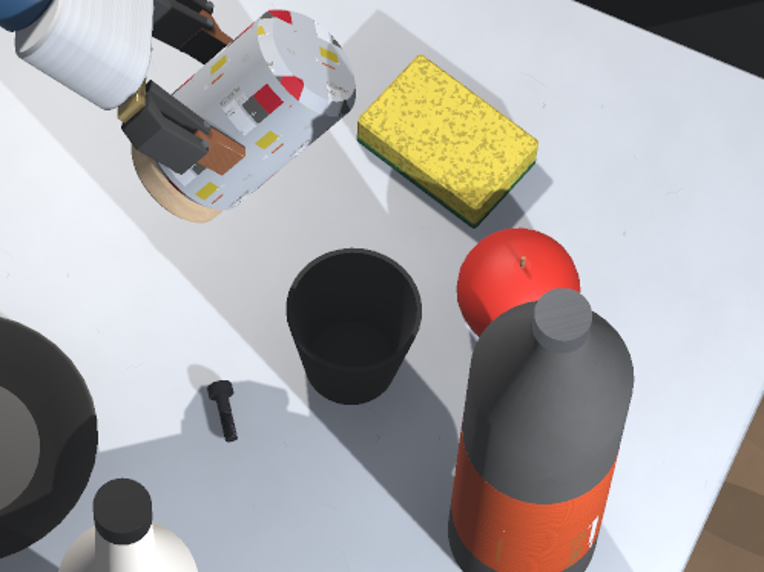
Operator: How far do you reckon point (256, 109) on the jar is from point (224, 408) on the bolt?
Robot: 0.26 metres.
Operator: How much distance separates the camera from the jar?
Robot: 2.09 metres.
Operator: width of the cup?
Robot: 0.08 metres.
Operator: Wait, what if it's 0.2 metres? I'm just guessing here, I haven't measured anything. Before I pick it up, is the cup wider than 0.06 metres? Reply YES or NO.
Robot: YES.
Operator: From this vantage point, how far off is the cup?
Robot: 2.31 metres.
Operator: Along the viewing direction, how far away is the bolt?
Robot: 2.28 metres.
